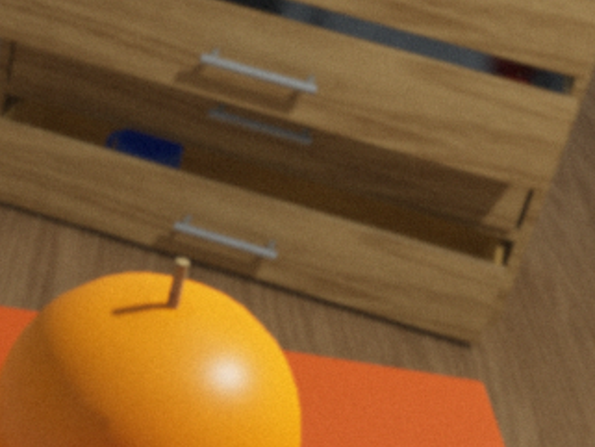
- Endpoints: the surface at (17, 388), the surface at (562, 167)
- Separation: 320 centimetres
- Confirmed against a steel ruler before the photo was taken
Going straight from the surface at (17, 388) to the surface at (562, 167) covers 320 centimetres.
